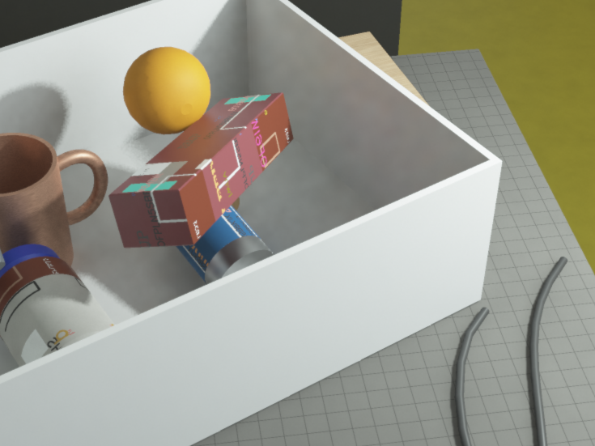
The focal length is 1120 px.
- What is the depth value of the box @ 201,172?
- 27.1 inches
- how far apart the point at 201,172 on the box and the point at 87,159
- 5.1 inches
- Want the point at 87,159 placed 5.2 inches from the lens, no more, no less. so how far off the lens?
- 30.8 inches
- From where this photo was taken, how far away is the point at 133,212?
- 26.8 inches
